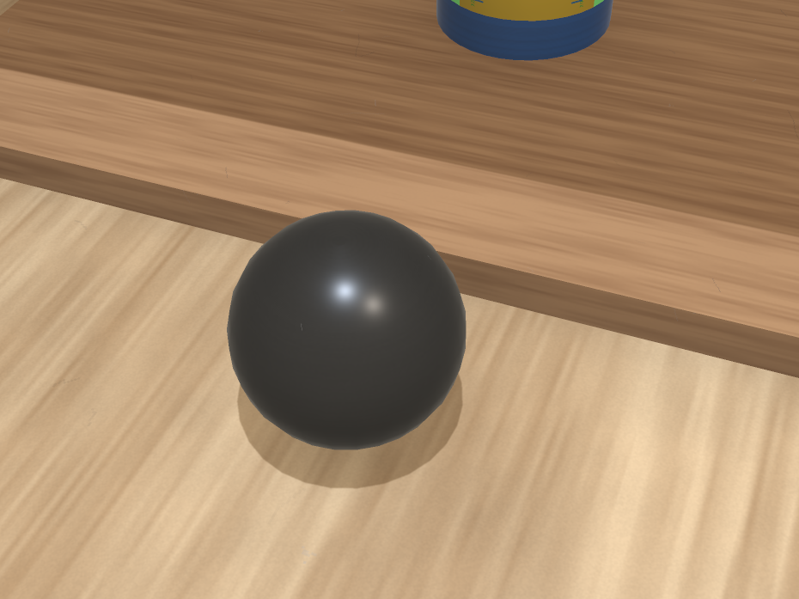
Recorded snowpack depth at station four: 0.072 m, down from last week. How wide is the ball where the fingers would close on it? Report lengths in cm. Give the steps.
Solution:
Depth ≈ 23.8 cm
Edge pixels: (252, 401), (441, 259)
Span in the image = √((441 - 252)² + (401 - 259)²) = 236 px
Focal length ≈ 1050 px
Physical span = depth × span in the image / focal length = 23.8 × 236 / 1050 = 5.3 cm
